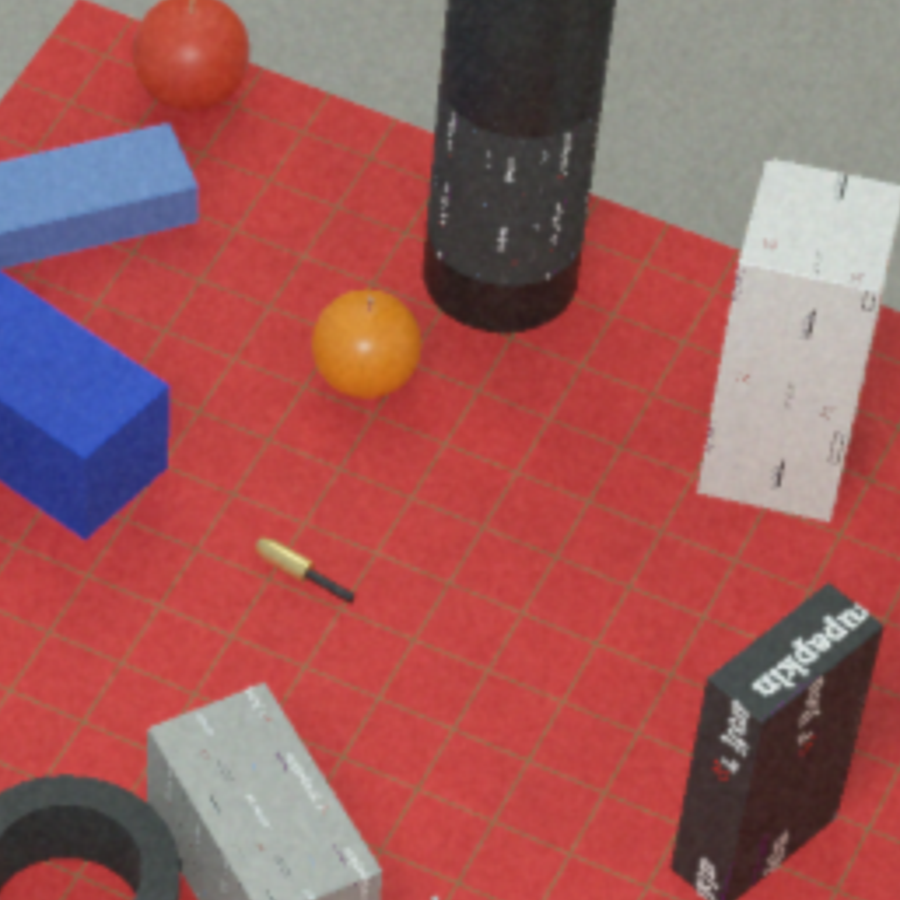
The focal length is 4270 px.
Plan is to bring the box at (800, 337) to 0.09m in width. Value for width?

0.07m

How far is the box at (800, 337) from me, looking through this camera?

2.19m

